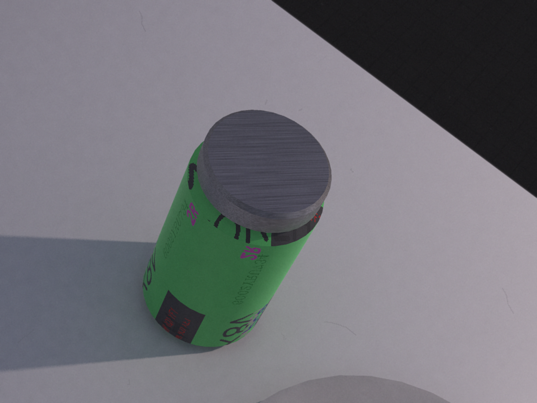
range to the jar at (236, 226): 0.485 metres
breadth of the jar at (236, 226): 0.064 metres
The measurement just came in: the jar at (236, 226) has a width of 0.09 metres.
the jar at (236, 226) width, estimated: 0.09 metres
